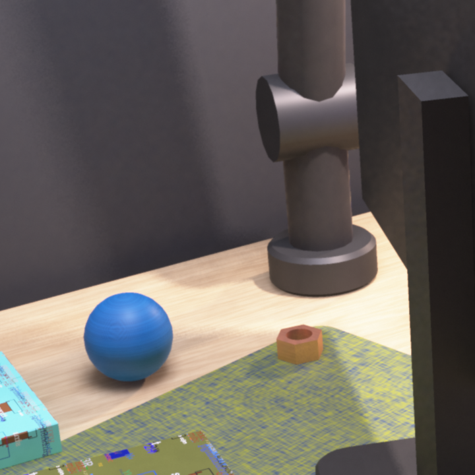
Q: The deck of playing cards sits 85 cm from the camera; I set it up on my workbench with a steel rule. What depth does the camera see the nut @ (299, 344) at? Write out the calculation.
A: True span ≈ 3.4 cm
Edge pixels: (277, 346), (322, 342)
Span in the image = √((322 - 277)² + (346 - 342)²) = 45 px
Focal length ≈ 1480 px
Distance = focal length × true span / span in the image = 1480 × 3.4 / 45 = 111.8 cm
